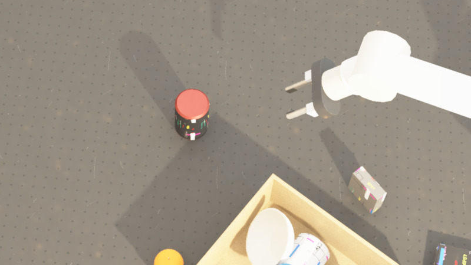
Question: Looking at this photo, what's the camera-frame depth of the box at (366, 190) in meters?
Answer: 2.47 m

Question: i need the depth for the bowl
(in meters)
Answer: 2.44 m

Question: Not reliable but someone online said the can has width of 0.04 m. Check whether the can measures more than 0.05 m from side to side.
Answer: Yes

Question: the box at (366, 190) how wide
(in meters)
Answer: 0.09 m

